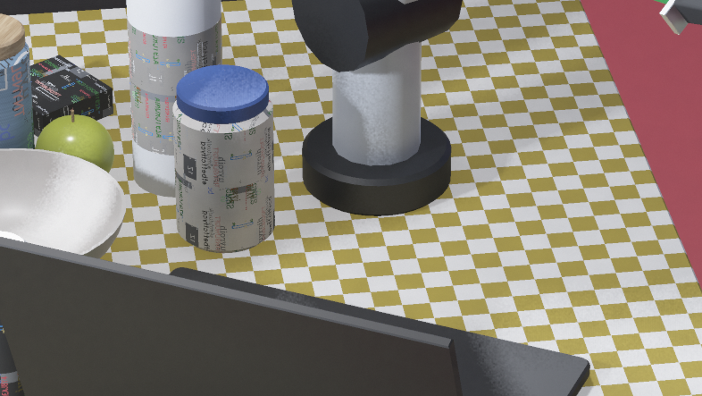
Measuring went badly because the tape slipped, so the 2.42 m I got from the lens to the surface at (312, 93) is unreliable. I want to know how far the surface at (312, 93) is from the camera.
2.91 m
